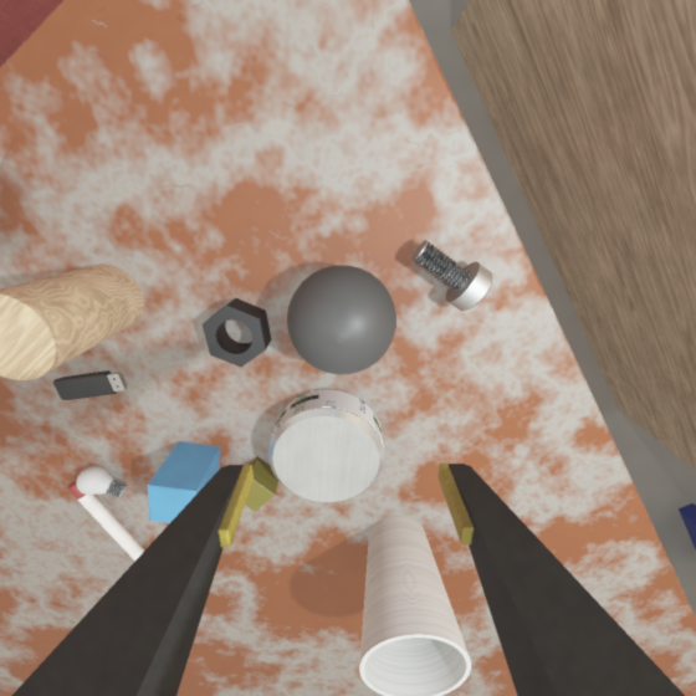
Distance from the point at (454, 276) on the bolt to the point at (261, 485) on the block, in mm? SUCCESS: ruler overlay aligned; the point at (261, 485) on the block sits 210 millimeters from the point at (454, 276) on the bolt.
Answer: 210 millimeters.
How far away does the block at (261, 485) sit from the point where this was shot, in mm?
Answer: Approx. 281 millimeters.
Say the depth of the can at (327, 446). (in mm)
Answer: Approx. 255 millimeters.
